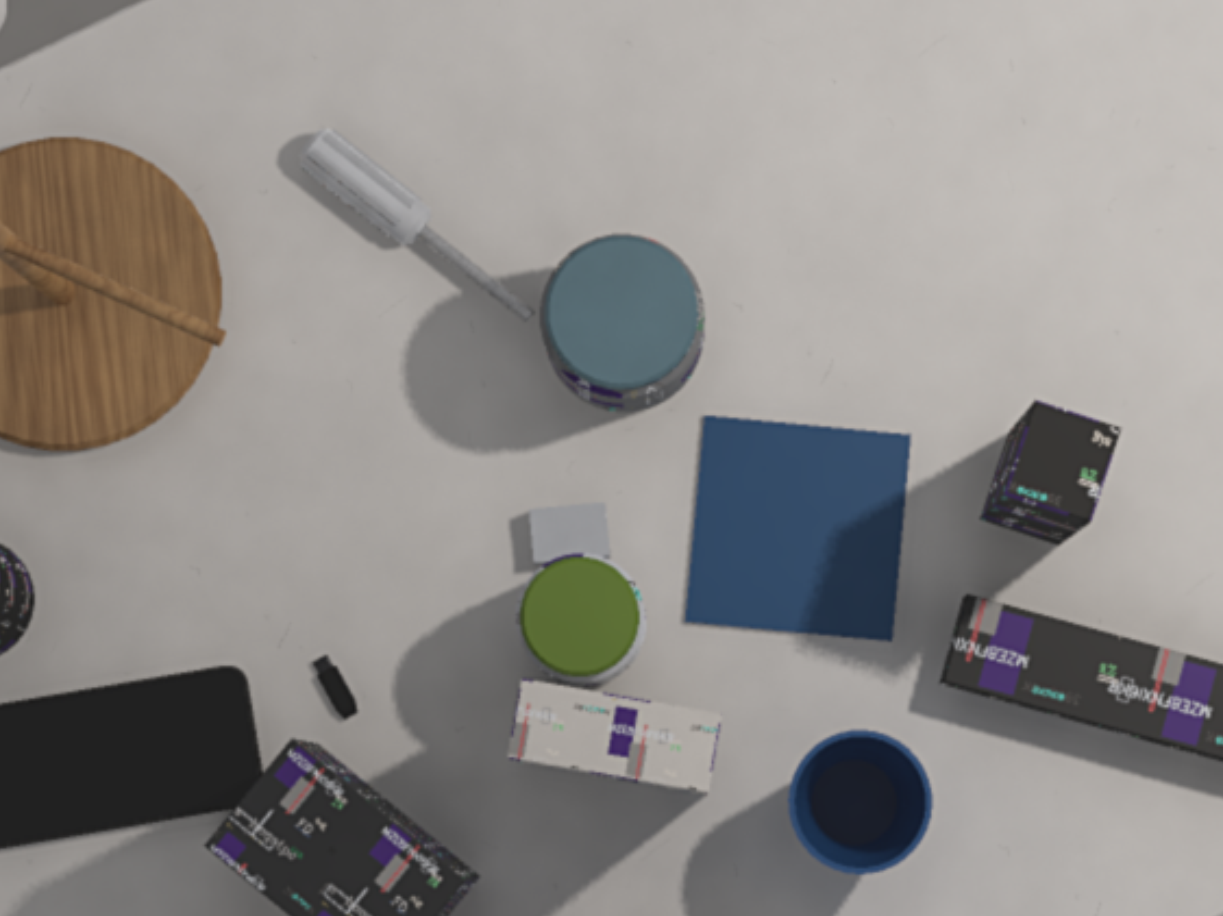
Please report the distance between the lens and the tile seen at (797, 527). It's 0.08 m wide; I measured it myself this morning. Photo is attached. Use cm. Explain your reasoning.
True span ~ 8.0 cm (given)
Edge pixels: (694, 518), (900, 538)
Apparent span = sqrt((900 - 694)**2 + (538 - 518)**2) = 207 px
Focal length ~ 4880 px
Distance = focal length * true span / apparent span = 4880 * 8.0 / 207 = 188.6 cm
